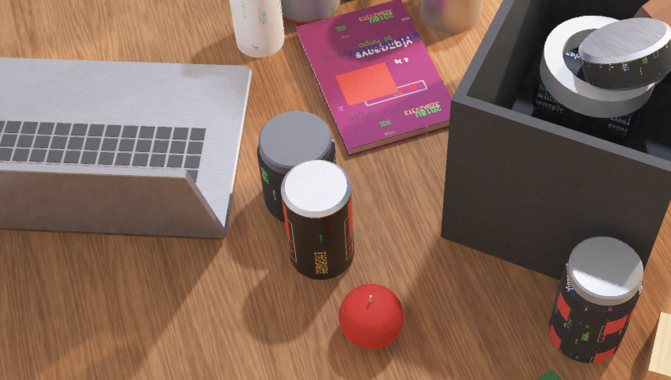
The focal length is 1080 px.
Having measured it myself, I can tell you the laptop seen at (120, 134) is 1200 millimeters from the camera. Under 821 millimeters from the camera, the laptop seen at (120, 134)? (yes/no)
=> no
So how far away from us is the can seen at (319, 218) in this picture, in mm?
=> 1000 millimeters
